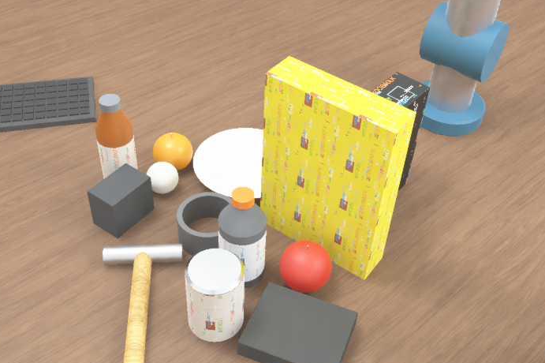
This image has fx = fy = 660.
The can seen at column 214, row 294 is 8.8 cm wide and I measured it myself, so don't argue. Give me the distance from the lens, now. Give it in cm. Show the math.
True size = 8.8 cm (your figure)
Edge pixels: (186, 295), (243, 295)
Apparent size = 243 - 186 = 57 px
Distance = focal length × true size / apparent size = 660 × 8.8 / 57 = 101.9 cm
